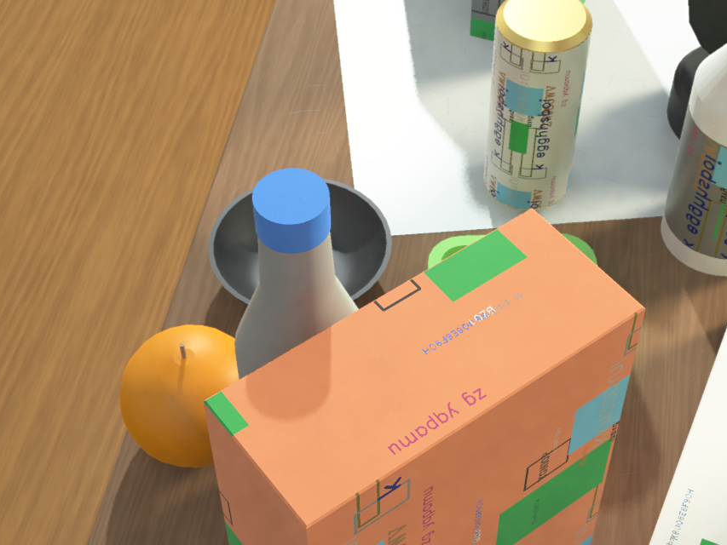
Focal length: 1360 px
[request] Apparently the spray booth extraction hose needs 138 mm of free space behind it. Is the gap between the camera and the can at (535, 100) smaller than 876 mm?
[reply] Yes
